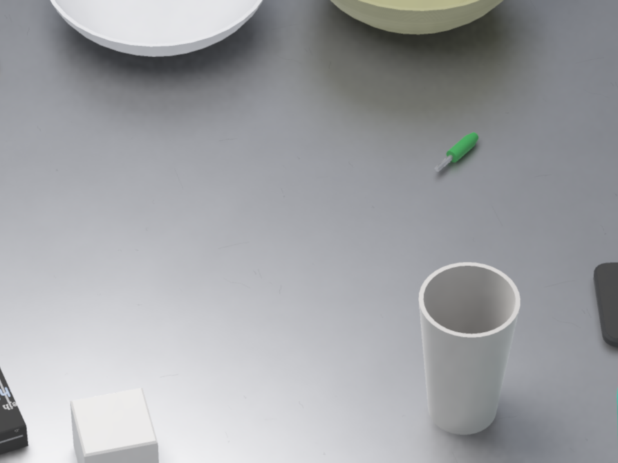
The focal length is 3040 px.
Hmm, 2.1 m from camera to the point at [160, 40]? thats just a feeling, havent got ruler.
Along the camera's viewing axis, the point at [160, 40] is 2.33 m out.
